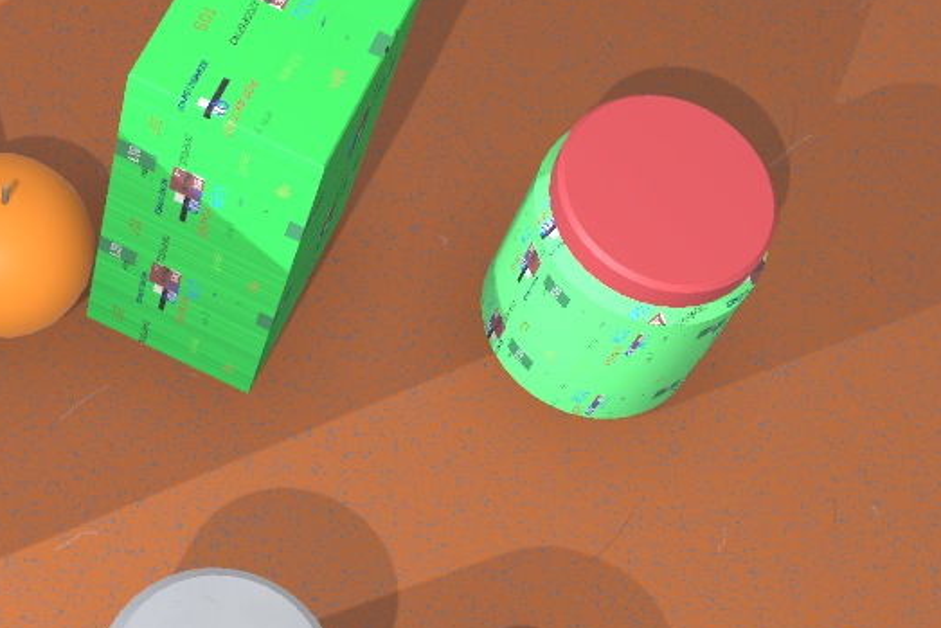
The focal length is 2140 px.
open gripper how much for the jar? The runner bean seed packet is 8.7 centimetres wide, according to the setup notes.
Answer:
about 8.6 centimetres
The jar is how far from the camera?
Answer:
about 74.7 centimetres
